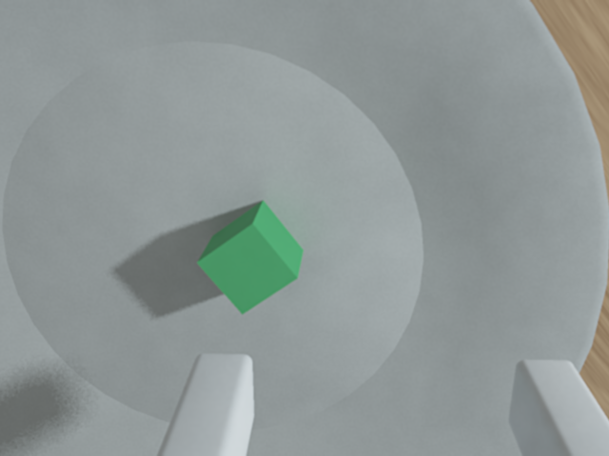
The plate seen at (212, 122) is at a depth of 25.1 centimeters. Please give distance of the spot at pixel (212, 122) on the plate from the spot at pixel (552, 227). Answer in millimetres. 140
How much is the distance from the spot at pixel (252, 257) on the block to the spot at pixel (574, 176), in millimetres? 124
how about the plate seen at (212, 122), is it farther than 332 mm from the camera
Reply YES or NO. NO
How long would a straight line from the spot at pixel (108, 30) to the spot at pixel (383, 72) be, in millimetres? 105
